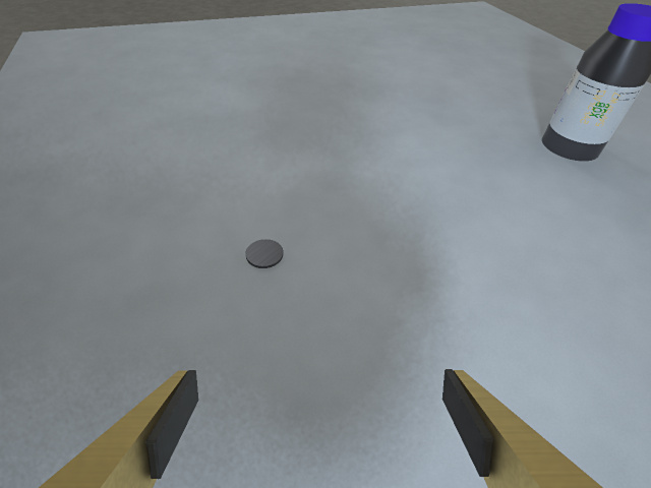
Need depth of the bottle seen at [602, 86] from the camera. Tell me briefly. About 10.2 in from the camera.
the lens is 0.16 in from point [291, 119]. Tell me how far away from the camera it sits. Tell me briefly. It looks closer to 12.9 in, so I'd double-check that 0.16 in.
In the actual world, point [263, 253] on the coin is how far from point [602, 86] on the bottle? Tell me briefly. Roughly 9.8 in.
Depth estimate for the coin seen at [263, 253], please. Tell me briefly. Looks like 8.6 in.
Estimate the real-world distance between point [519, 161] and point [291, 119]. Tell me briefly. Straight line: 7.2 in.
